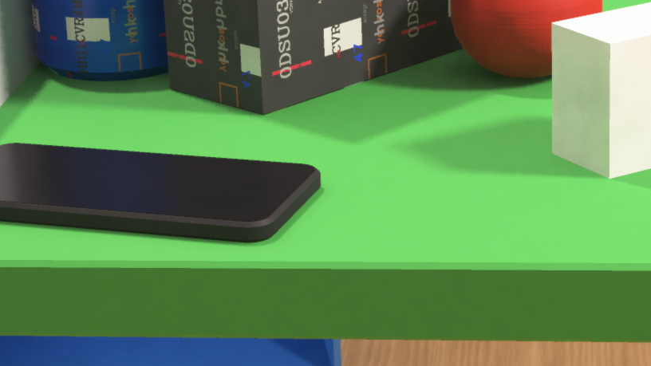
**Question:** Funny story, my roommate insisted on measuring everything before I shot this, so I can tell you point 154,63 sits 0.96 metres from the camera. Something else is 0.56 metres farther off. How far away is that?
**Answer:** Going by the figure you gave, it's 1.52 metres.

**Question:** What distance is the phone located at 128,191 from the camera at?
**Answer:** 0.796 metres.

